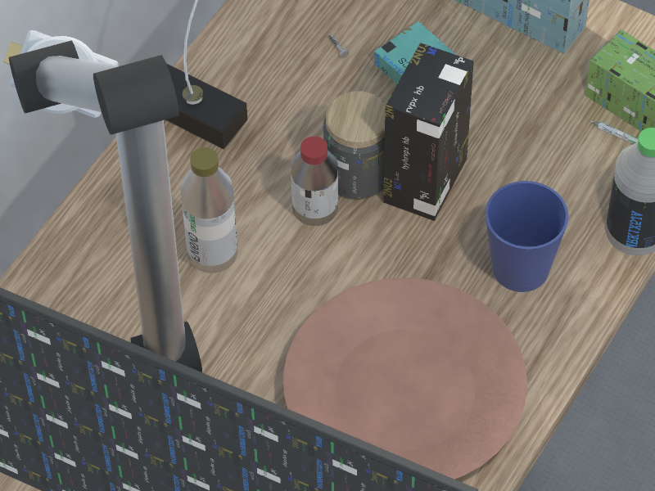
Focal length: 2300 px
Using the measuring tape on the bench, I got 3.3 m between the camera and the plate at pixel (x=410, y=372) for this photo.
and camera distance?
3.3 m
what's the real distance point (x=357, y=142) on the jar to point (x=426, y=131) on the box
0.13 m
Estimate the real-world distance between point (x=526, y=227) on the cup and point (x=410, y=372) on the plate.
0.29 m
